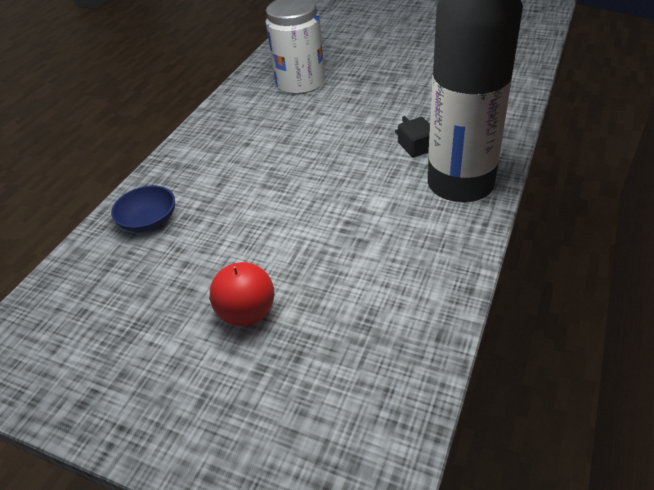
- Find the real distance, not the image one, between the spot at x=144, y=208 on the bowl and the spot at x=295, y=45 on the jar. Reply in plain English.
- Between the spot at x=144, y=208 on the bowl and the spot at x=295, y=45 on the jar, the distance is 34.6 cm.
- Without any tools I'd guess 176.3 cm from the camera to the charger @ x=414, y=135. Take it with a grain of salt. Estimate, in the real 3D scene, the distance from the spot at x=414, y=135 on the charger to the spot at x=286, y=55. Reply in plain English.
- Between the spot at x=414, y=135 on the charger and the spot at x=286, y=55, the distance is 26.2 cm.
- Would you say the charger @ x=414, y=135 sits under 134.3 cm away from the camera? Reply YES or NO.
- YES
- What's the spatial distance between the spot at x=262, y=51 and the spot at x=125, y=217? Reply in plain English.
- Taking depth into account, the spot at x=262, y=51 and the spot at x=125, y=217 are 47.9 cm apart.
